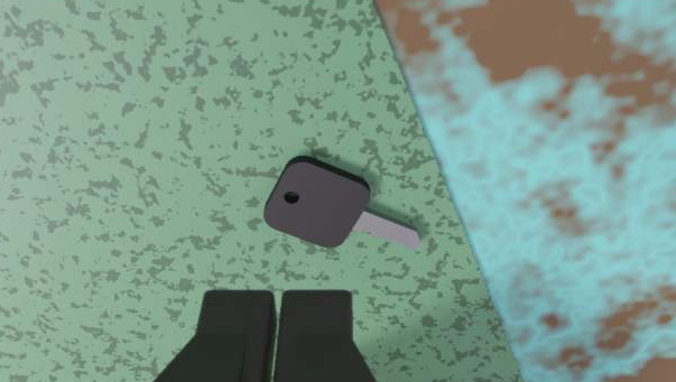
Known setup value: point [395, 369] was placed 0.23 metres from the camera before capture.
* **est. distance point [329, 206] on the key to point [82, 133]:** 0.06 metres.
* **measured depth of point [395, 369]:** 0.23 metres.
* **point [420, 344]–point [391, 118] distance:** 0.08 metres.
